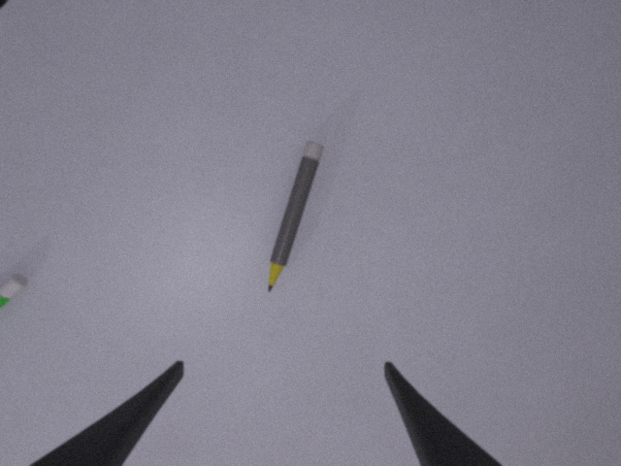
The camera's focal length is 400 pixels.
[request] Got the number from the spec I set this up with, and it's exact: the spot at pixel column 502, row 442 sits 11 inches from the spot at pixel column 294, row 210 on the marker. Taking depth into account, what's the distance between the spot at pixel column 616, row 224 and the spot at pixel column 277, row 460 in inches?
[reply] 13.8 inches.
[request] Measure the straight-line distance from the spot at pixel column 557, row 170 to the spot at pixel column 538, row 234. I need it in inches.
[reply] 2.1 inches.
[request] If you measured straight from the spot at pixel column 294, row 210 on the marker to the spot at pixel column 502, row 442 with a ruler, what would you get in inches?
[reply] 11 inches.
